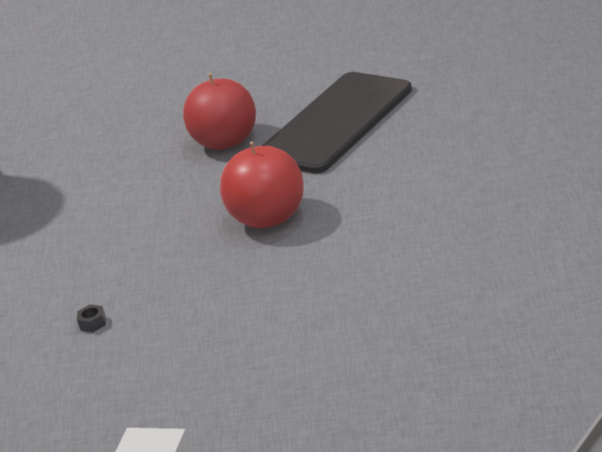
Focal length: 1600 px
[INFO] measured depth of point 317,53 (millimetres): 1475
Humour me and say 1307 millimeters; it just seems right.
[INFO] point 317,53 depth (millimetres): 1475
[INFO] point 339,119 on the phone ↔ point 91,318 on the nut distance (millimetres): 303
